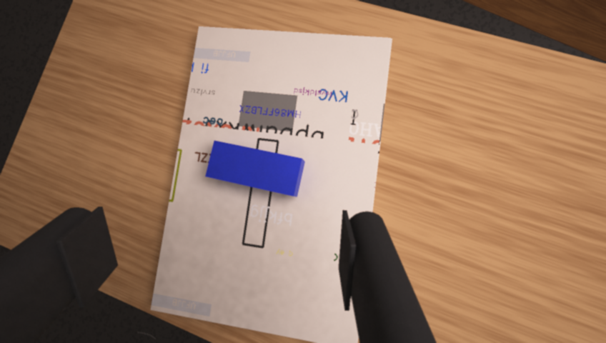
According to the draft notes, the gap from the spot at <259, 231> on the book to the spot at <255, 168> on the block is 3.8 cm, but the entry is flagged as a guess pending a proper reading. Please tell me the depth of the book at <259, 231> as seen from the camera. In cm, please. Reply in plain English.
Seen from the camera, the book at <259, 231> lies at a depth of 20.6 cm.
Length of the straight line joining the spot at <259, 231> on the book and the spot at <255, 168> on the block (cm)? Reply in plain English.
Going straight from the spot at <259, 231> on the book to the spot at <255, 168> on the block covers 4.3 cm.
